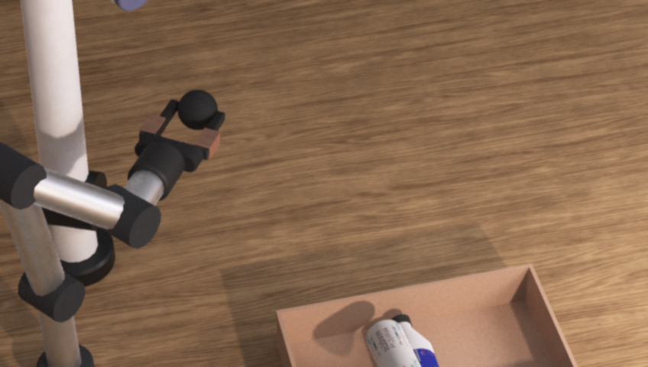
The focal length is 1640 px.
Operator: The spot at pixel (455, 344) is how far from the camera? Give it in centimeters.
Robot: I'd say 236cm.
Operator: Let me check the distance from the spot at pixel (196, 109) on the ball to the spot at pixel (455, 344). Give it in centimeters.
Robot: Straight line: 50cm.
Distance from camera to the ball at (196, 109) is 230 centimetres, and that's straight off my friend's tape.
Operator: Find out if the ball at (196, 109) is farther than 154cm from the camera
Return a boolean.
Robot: true
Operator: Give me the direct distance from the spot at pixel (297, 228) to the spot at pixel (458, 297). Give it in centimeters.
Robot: It comes to 30cm.
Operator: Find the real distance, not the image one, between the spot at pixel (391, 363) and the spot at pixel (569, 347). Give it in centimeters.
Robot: I get 32cm.
